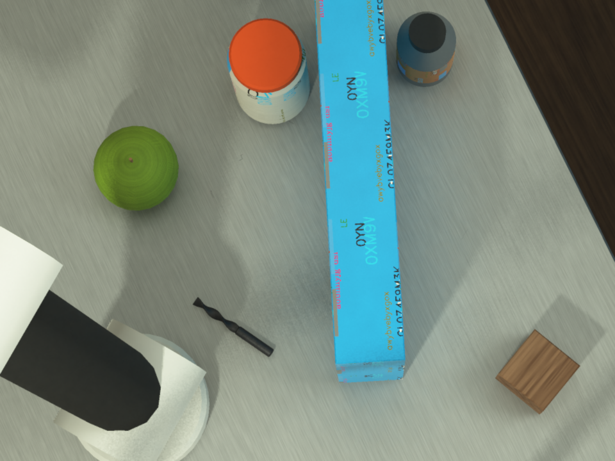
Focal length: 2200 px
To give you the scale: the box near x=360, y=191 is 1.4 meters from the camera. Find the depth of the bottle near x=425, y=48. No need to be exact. 1.5 meters
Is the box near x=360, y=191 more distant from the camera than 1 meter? yes
